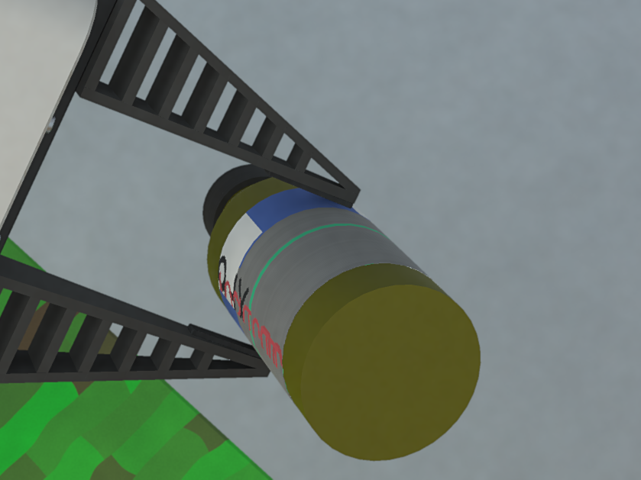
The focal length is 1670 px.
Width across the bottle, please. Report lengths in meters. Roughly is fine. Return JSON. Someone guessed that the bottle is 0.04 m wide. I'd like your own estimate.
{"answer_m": 0.05}

